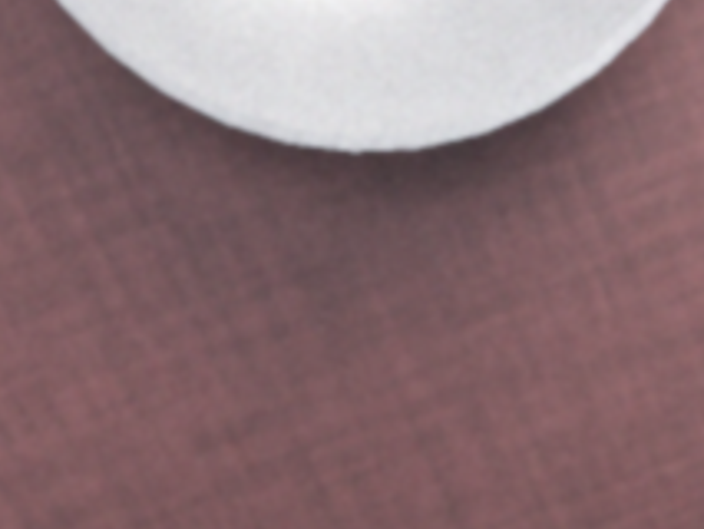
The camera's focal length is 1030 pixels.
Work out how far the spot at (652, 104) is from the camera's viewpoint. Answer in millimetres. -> 273
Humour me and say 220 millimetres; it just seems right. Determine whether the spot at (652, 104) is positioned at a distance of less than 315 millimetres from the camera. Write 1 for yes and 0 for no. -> 1
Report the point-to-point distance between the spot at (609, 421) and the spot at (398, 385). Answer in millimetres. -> 62
